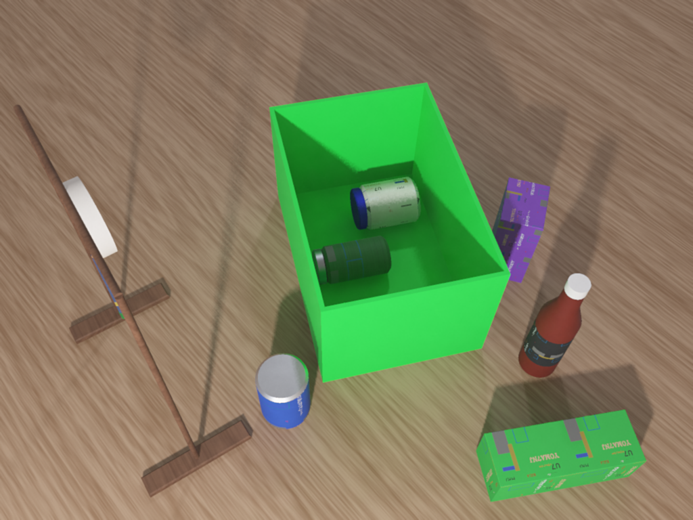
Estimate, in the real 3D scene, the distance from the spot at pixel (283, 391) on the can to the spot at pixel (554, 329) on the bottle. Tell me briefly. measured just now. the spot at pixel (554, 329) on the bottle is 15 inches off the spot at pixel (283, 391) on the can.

Using the given value, 15 inches.

